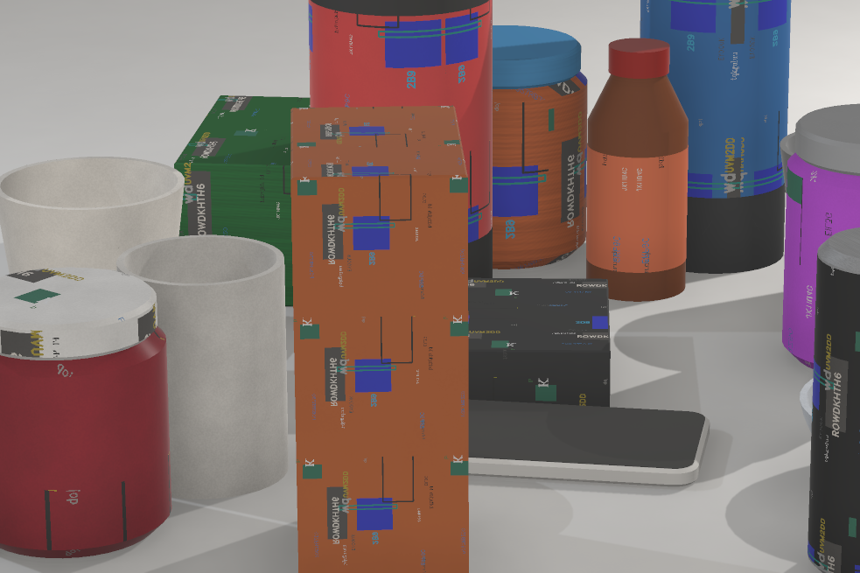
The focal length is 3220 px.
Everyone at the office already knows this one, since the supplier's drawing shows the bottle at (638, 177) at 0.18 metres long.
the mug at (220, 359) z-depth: 1.84 metres
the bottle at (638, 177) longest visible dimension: 0.18 metres
